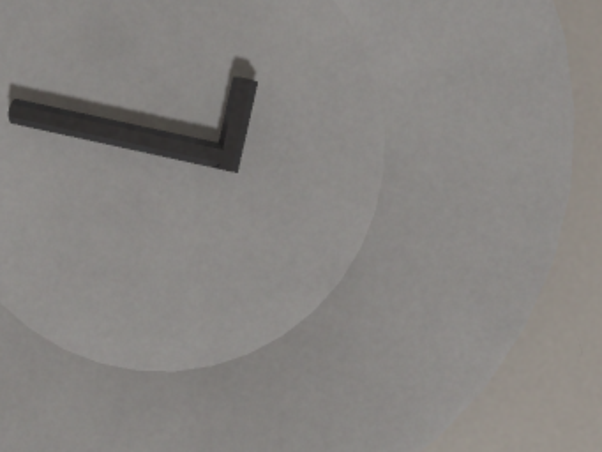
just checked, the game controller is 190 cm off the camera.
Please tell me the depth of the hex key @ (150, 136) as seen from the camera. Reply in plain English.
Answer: Estimated at 25.5 cm.
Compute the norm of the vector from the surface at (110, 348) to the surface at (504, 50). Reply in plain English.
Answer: Straight line: 15.3 cm.
